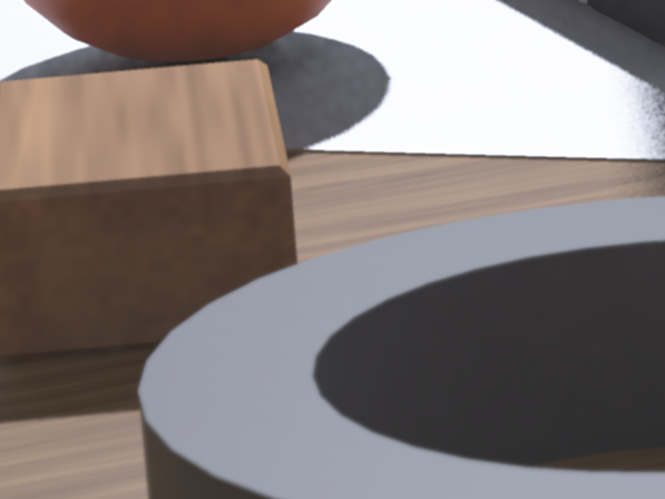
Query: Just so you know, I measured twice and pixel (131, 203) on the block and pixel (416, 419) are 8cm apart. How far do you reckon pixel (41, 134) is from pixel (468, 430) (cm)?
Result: 11cm
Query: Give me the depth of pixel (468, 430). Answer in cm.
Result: 53cm
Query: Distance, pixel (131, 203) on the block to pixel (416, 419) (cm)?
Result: 8cm
